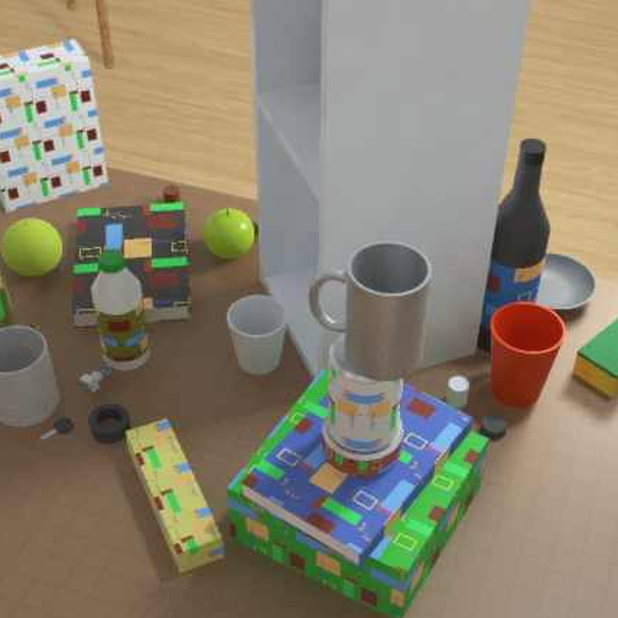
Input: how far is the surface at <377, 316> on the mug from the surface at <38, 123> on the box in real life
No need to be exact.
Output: roughly 0.79 m
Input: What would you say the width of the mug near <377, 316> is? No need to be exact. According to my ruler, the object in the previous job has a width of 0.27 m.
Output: roughly 0.11 m
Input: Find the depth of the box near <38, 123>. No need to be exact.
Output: roughly 1.53 m
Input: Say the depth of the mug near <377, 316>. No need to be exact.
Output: roughly 0.96 m
